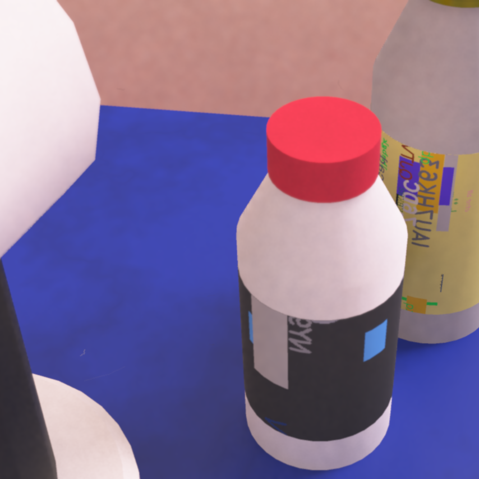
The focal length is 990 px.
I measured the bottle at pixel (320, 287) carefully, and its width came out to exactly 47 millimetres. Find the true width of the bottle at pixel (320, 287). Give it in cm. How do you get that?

Physical size ~ 4.7 cm (your figure)
Answer: 4.7 cm
